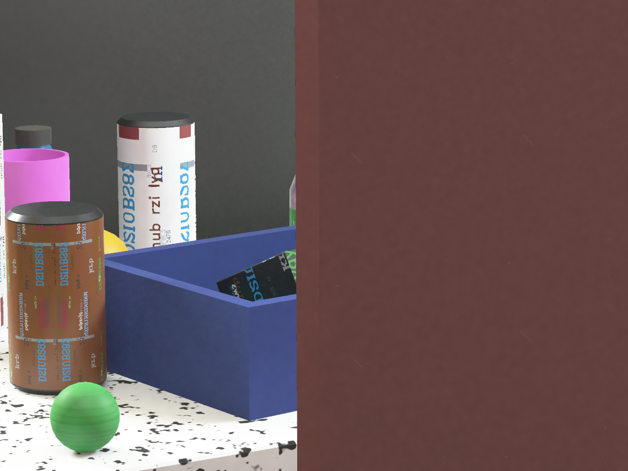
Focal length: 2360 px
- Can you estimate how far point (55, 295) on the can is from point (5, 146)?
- Approximately 52.3 centimetres.
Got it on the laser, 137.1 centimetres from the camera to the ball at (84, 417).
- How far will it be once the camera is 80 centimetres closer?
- 57.1 centimetres.
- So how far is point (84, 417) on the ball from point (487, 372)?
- Approximately 40.4 centimetres.
